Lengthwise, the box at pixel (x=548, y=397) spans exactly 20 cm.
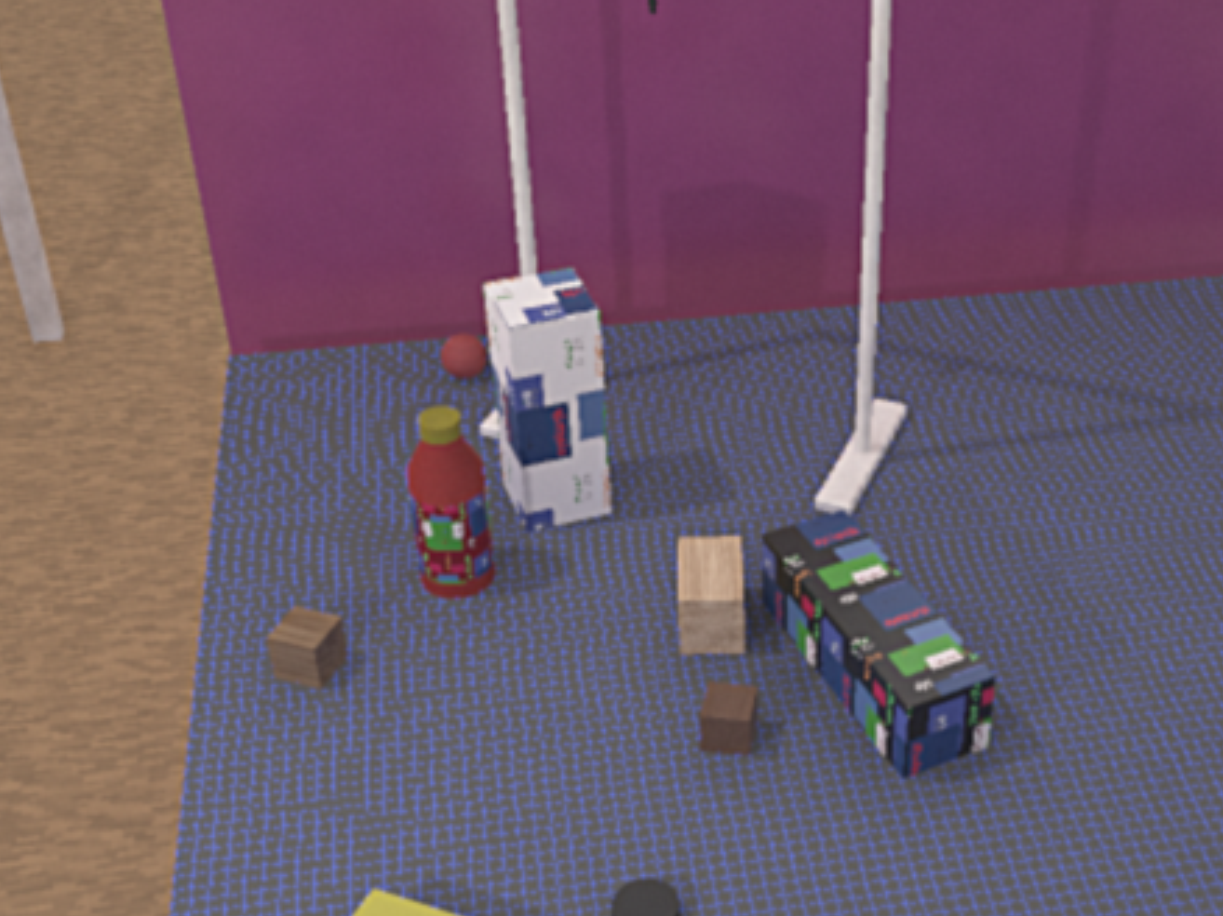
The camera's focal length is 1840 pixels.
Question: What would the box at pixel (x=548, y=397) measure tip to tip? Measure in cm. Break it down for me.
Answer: Physical size ~ 20.0 cm (your figure)
There's nothing to calculate: the length is 20.0 cm.
